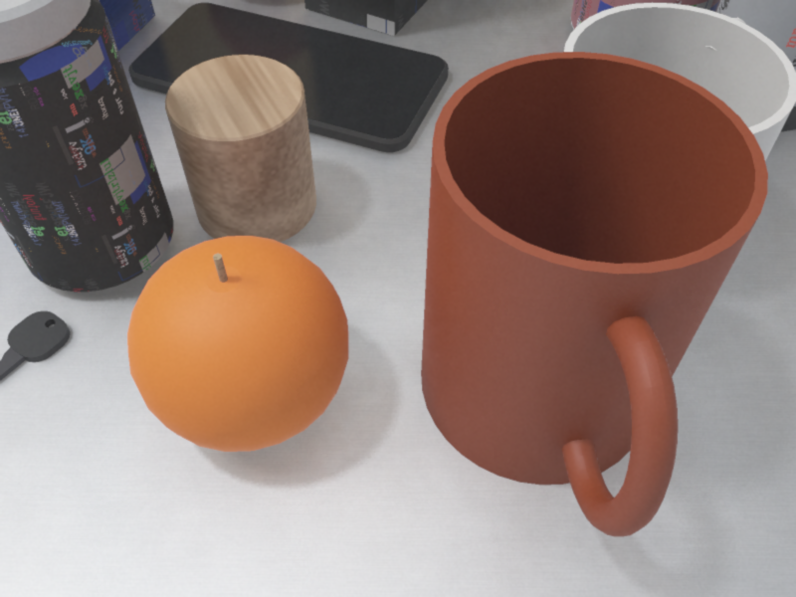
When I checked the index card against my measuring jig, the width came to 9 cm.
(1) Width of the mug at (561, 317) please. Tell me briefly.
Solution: Probably around 7.5 cm.
